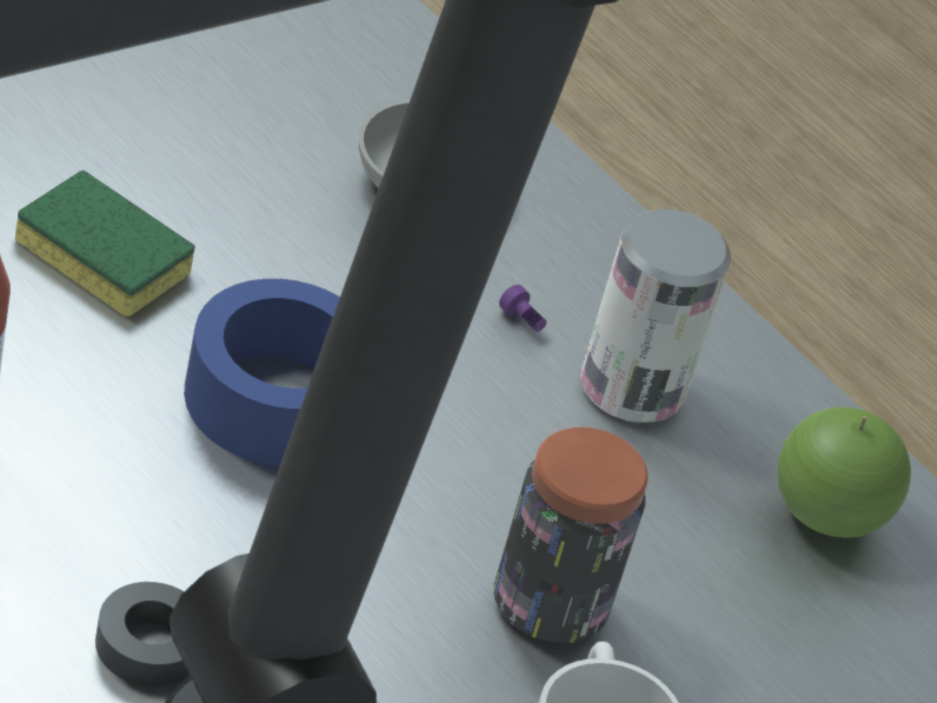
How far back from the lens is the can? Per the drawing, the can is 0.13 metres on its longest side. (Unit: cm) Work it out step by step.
Real size = 13.0 cm (from the question)
Opposite edges: (622, 418), (687, 212)
Apparent size = √((687 − 622)² + (418 − 212)²) = 216 px
Focal length ≈ 3370 px
Distance from the camera = focal length × real size ÷ apparent size = 3370 × 13.0 ÷ 216 = 202.8 cm
